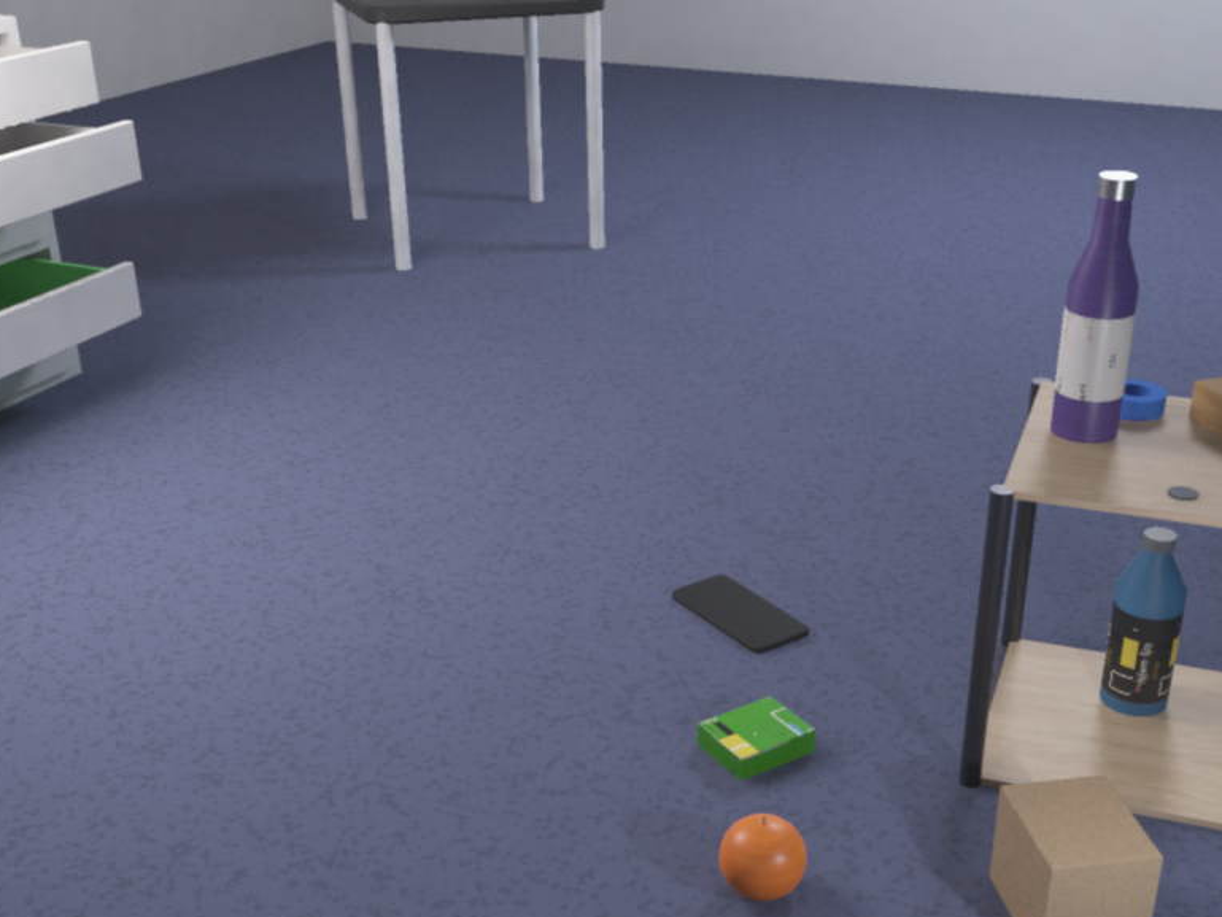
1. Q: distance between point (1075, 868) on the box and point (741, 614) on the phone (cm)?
Between point (1075, 868) on the box and point (741, 614) on the phone, the distance is 59.6 cm.
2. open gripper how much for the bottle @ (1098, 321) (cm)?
Measured across, the bottle @ (1098, 321) comes to 5.7 cm.
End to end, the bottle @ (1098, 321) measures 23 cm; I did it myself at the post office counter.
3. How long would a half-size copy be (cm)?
That would be 11.5 cm.
